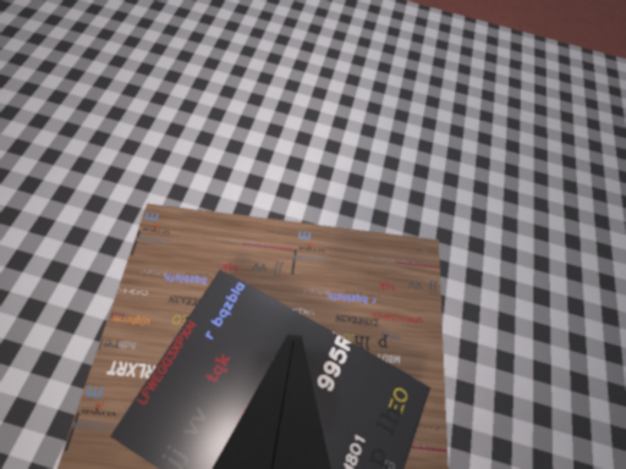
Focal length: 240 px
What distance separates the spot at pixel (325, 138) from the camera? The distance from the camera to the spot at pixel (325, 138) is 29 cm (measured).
29 cm
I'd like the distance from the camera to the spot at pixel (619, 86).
34.7 cm
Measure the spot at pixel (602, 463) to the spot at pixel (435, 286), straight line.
19.8 cm
